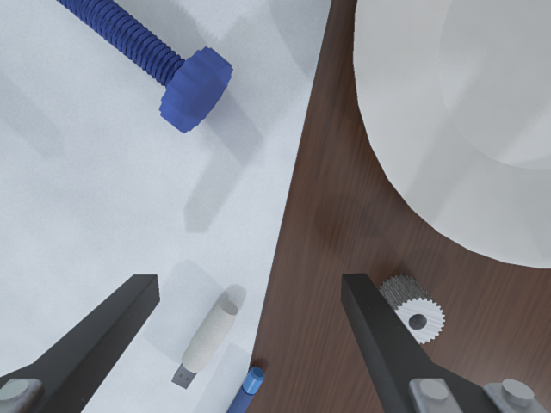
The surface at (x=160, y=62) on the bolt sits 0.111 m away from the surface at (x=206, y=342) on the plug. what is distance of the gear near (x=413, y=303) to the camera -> around 0.117 m
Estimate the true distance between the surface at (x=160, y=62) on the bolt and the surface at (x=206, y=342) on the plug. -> 0.111 m
